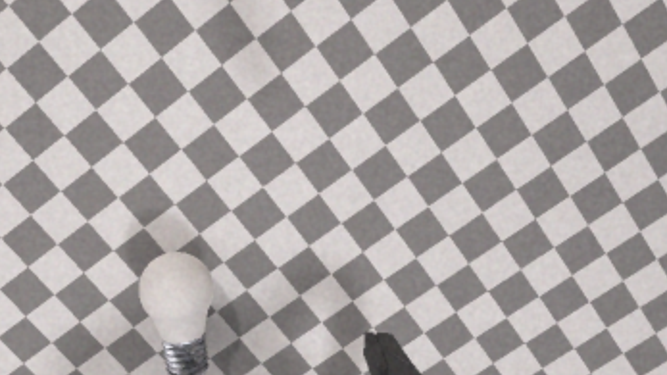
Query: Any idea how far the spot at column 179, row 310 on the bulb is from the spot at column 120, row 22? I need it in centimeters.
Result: roughly 7.3 cm
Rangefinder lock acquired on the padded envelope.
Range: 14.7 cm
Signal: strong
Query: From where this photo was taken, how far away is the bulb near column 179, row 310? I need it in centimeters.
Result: roughly 18.4 cm
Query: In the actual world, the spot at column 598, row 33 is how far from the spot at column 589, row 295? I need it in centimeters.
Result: roughly 7.3 cm
